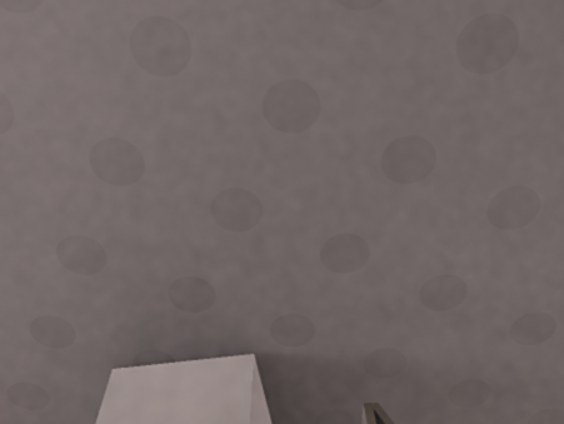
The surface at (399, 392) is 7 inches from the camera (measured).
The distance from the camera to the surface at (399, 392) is 7 inches.
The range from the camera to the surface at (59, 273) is 6 inches.
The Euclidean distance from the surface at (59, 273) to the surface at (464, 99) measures 4 inches.
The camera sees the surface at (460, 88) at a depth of 5 inches.
